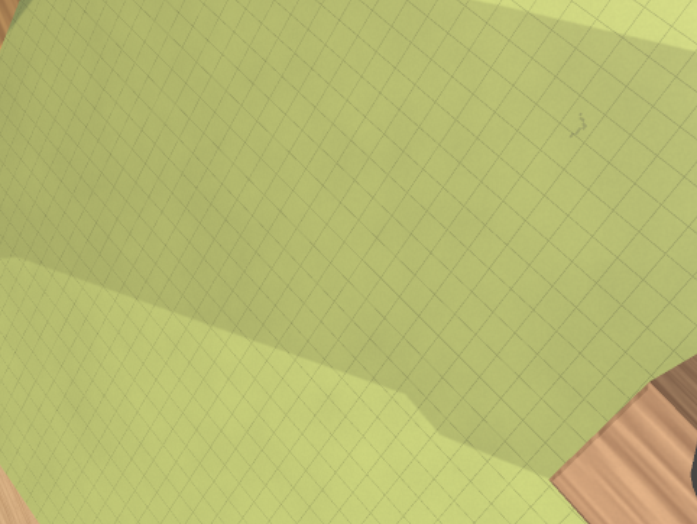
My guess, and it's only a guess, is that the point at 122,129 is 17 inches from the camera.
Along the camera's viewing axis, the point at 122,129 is 12.4 inches out.
